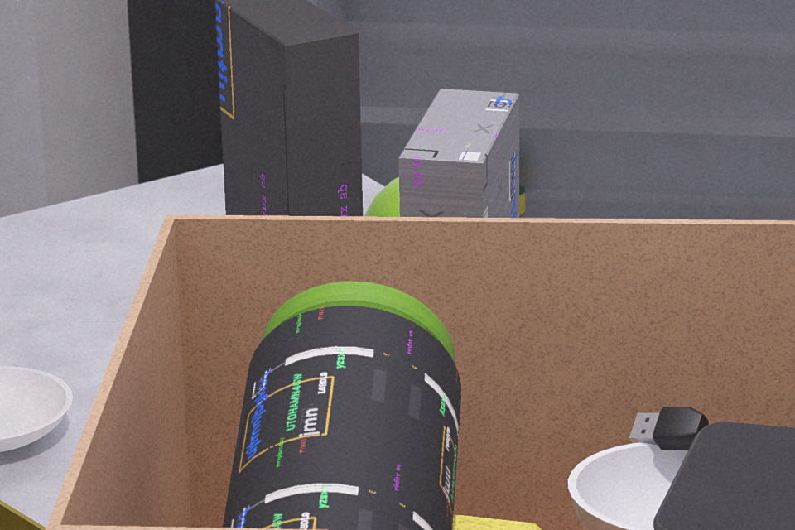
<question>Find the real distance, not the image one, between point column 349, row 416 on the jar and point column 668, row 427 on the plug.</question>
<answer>approx. 151 millimeters</answer>
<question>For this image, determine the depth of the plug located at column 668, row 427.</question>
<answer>approx. 1007 millimeters</answer>
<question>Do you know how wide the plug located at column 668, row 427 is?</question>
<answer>approx. 17 millimeters</answer>
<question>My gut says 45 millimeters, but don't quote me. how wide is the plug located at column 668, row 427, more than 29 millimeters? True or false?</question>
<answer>false</answer>
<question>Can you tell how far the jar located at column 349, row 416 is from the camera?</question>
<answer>approx. 917 millimeters</answer>
